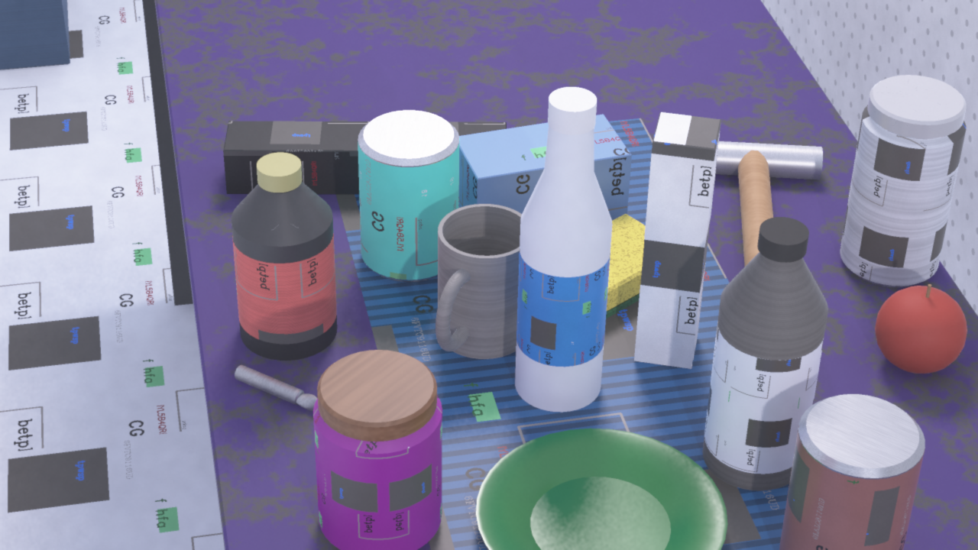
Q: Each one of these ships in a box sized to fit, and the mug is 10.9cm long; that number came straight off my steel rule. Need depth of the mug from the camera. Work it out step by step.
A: Real size ≈ 10.9 cm (from the question)
Endpoints: (474, 357), (480, 204)
Apparent size = √((480 − 474)² + (357 − 204)²) = 153 px
Focal length ≈ 1820 px
Distance = focal length × real size / apparent size = 1820 × 10.9 / 153 = 129.7 cm
